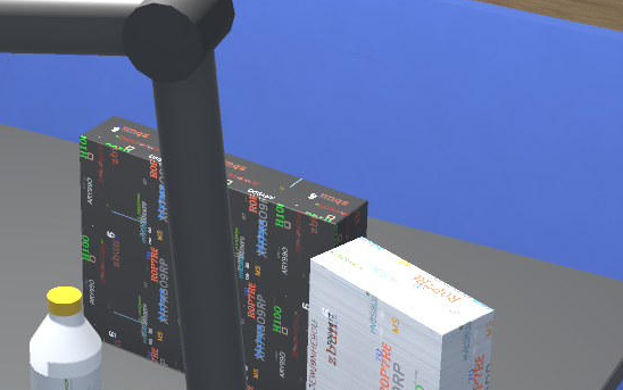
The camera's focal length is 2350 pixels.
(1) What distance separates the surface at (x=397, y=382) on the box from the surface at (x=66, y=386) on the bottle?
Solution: 0.3 metres
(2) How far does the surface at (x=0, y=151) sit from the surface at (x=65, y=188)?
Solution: 0.12 metres
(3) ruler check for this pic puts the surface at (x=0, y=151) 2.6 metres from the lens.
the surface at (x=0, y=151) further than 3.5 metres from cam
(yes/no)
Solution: no
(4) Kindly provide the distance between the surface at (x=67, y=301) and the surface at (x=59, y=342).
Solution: 0.04 metres
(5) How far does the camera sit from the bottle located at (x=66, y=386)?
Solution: 2.03 metres
